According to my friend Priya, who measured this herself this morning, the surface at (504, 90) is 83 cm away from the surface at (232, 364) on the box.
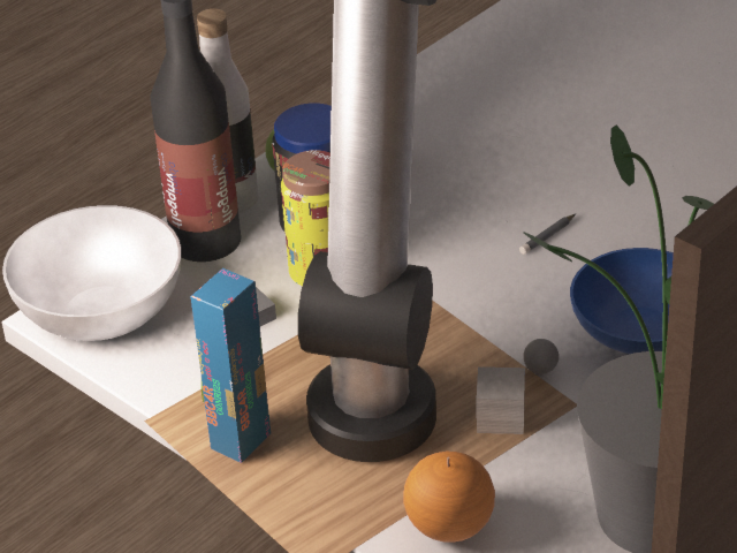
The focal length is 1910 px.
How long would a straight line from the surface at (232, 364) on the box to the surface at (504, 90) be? Straight line: 83 cm.
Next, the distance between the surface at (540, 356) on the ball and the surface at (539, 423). Straight line: 8 cm.
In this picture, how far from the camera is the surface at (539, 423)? 222 cm.
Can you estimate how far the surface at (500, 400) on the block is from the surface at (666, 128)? I get 66 cm.
